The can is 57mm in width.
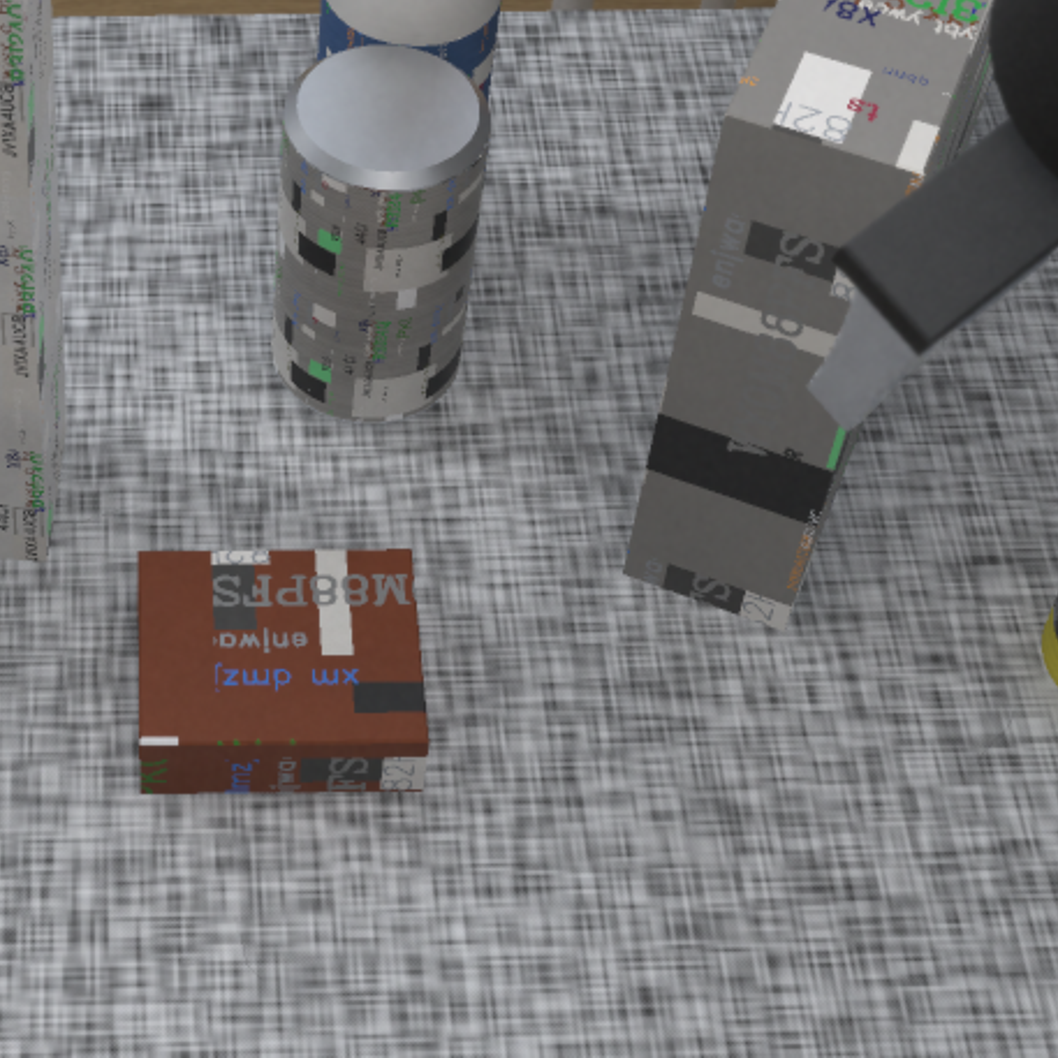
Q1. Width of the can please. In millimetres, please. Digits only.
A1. 57

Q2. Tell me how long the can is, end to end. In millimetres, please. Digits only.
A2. 118

